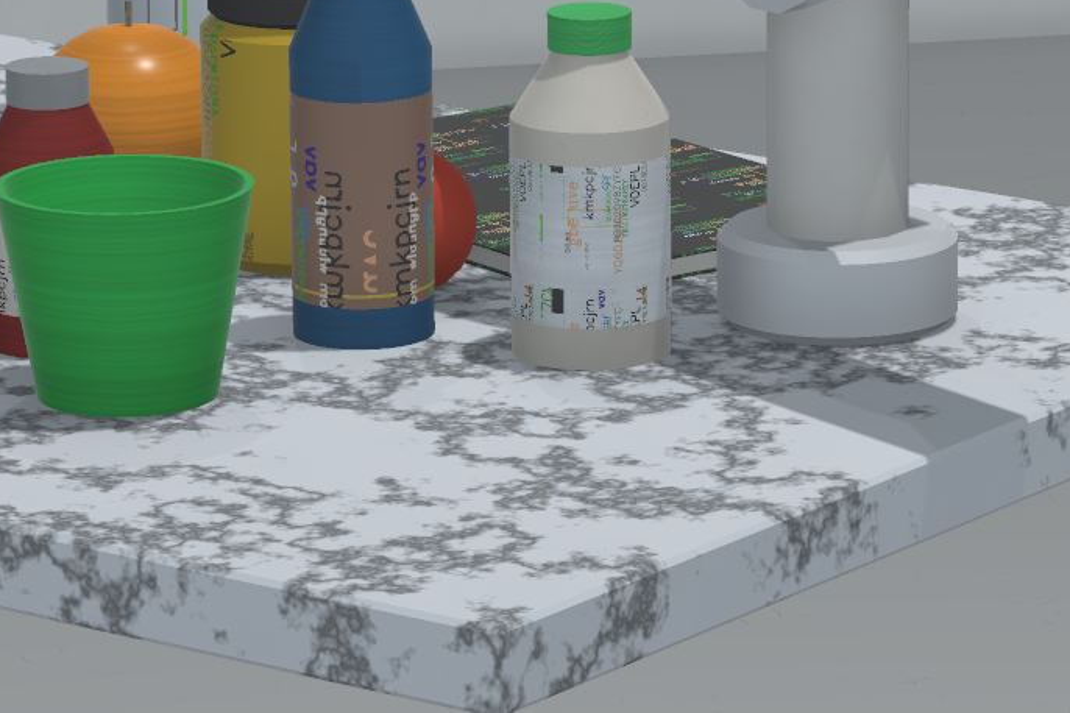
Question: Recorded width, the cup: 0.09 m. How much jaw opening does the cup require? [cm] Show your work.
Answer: Real size = 9.0 cm (from the question)
There's nothing to calculate: the width is 9.0 cm.
